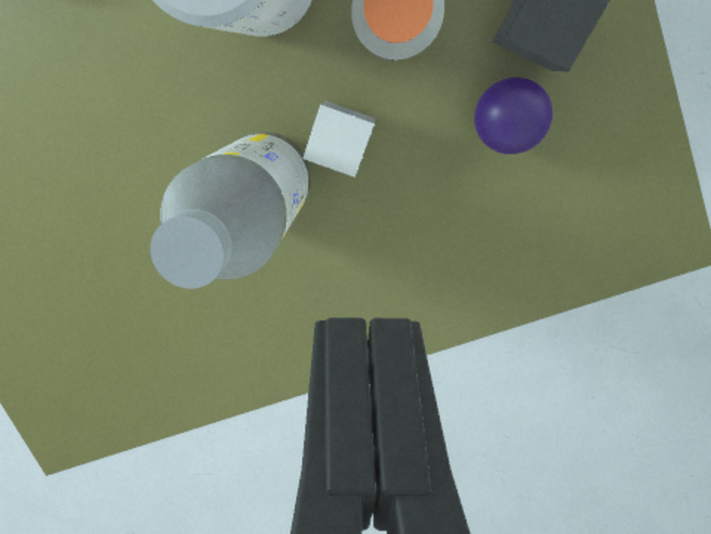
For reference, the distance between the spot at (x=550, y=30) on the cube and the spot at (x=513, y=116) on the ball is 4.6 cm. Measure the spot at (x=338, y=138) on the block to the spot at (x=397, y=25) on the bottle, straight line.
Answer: roughly 9.4 cm
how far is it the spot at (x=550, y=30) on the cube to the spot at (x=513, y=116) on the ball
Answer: 4.6 cm
